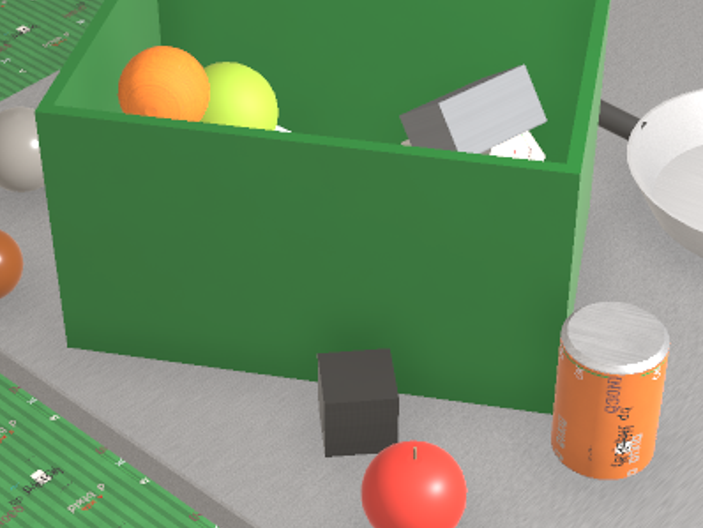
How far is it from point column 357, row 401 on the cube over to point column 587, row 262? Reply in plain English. Approximately 0.295 meters.
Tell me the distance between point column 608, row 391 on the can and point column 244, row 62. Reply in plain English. Approximately 0.458 meters.
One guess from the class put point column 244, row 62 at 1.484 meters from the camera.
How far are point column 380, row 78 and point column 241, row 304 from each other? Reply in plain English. 0.26 meters or so.
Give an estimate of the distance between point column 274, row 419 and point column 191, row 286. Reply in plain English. Straight line: 0.115 meters.
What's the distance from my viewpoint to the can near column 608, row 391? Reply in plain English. 1.151 meters.
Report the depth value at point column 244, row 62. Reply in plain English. The depth is 1.426 meters.
